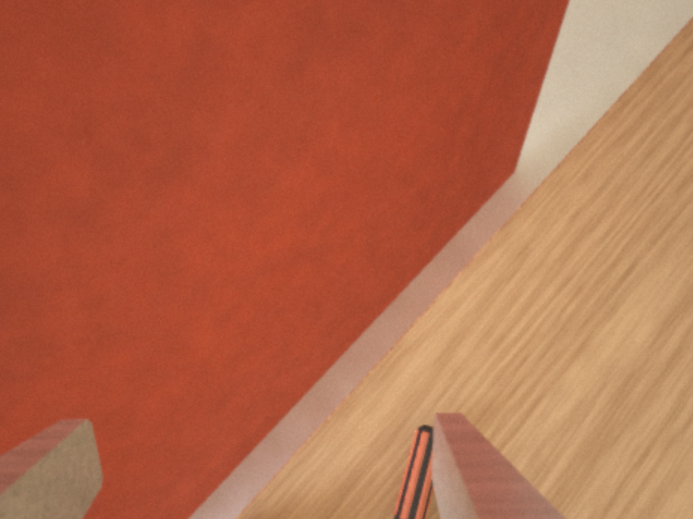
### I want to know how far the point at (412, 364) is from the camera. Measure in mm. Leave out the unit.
326

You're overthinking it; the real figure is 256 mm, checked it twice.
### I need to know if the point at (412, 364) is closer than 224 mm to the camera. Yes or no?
no

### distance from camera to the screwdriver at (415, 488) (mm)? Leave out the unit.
214

